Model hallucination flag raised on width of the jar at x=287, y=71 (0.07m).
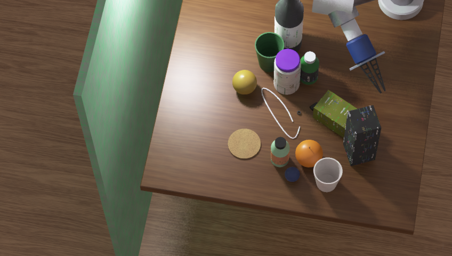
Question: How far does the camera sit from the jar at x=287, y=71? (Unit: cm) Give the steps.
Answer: Real size ~ 6.9 cm
Opposite edges: (274, 71), (300, 71)
Size in the image = 300 - 274 = 26 px
Focal length ~ 1370 px
Depth = focal length * real size / size in the image = 1370 * 6.9 / 26 = 363.6 cm
